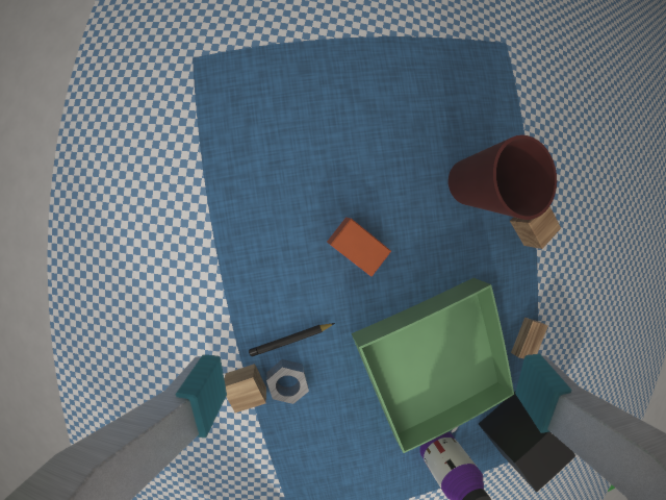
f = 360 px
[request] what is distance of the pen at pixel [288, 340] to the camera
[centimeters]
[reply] 34.8
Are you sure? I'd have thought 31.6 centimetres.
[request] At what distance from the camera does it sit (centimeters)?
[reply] 34.8
